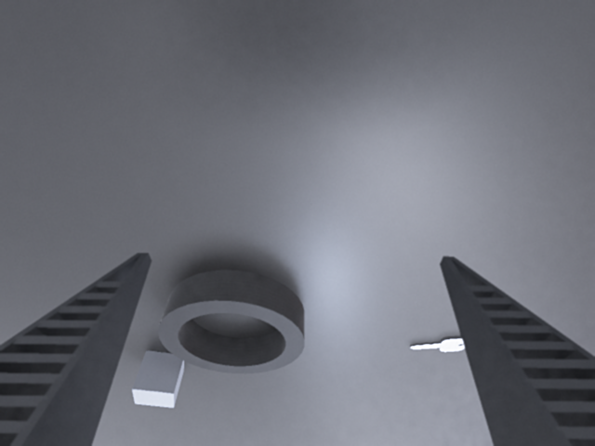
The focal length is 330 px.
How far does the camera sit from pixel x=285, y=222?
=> Around 18.8 cm
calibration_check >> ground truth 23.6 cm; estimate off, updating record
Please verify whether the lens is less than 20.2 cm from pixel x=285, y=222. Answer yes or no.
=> No
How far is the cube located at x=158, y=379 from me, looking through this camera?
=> Around 35.1 cm
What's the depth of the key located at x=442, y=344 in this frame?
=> Around 34.3 cm
